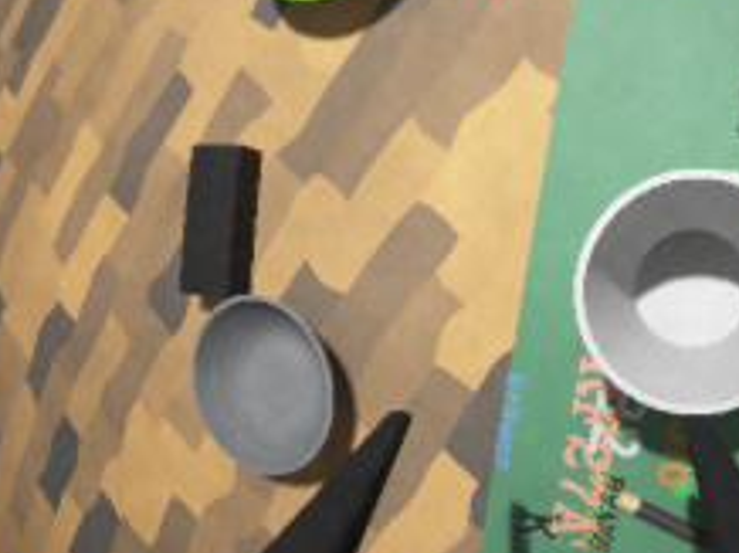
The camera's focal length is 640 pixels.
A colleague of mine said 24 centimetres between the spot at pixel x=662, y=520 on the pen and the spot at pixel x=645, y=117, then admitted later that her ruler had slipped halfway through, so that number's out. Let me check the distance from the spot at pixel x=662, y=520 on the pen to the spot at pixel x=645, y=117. approximately 19 centimetres
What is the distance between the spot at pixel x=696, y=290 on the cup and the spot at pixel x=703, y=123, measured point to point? approximately 7.7 centimetres
